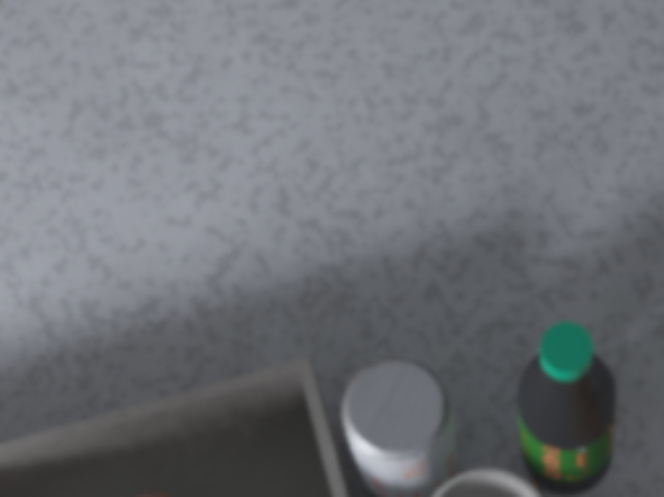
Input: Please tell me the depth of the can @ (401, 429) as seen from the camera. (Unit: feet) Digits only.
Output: 4.6
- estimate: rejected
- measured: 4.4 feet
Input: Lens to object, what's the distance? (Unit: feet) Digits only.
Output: 4.4
